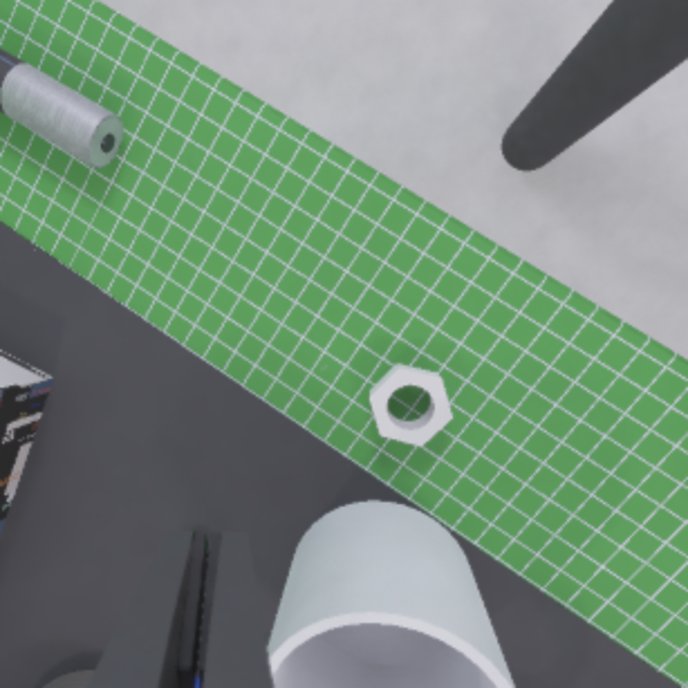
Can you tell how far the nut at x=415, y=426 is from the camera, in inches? 8 inches
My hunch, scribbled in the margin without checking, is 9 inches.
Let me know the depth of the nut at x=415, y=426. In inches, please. 8 inches
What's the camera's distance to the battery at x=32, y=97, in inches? 7 inches
